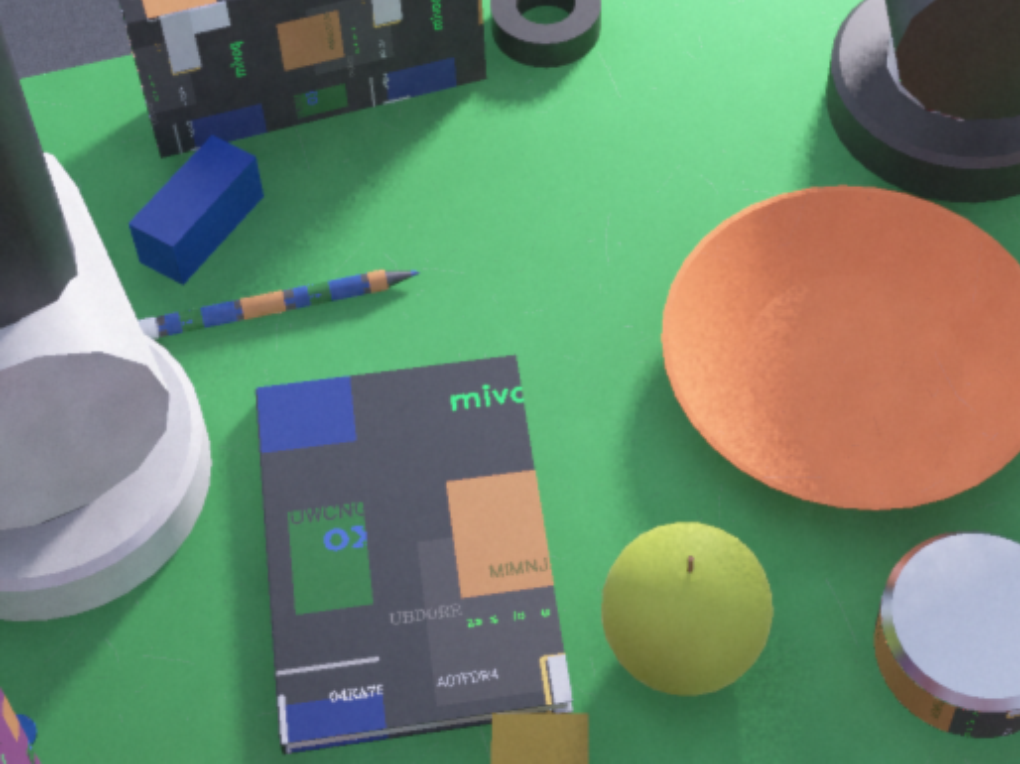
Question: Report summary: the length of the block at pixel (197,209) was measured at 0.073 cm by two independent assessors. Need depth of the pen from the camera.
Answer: 0.976 m

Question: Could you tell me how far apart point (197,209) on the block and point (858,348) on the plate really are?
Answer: 0.324 m

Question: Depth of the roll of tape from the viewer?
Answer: 1.068 m

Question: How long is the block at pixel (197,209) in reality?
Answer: It looks closer to 0.073 m, so I'd double-check that 0.073 cm.

